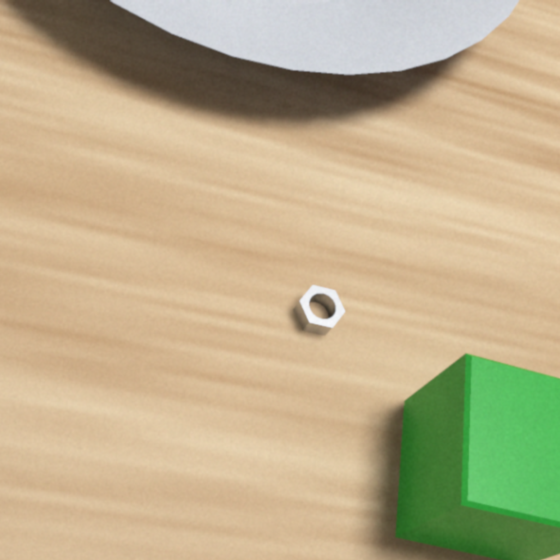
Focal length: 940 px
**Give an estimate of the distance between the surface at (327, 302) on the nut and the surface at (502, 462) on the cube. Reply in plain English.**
Between the surface at (327, 302) on the nut and the surface at (502, 462) on the cube, the distance is 58 mm.

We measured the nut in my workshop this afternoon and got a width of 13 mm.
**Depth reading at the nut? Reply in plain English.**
The nut sits 239 mm from the camera.

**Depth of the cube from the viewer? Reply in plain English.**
The cube sits 197 mm from the camera.

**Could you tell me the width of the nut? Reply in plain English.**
The nut has a width of 13 mm.

